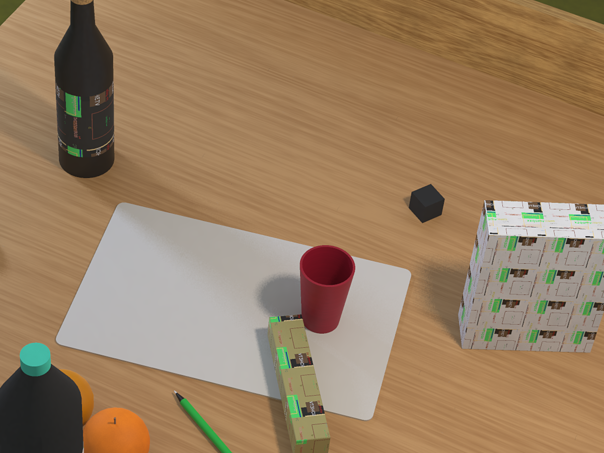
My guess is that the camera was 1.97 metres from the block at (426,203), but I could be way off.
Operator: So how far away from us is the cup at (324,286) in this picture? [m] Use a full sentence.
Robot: The cup at (324,286) has a depth from the camera of 1.96 metres.
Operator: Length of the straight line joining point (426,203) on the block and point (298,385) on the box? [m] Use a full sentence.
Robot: The segment joining point (426,203) on the block and point (298,385) on the box has a length of 0.36 metres.
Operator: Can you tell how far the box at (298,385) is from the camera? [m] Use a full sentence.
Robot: The range from the camera to the box at (298,385) is 1.93 metres.
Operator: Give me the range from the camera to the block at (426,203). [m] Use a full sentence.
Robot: The block at (426,203) has a depth from the camera of 2.17 metres.
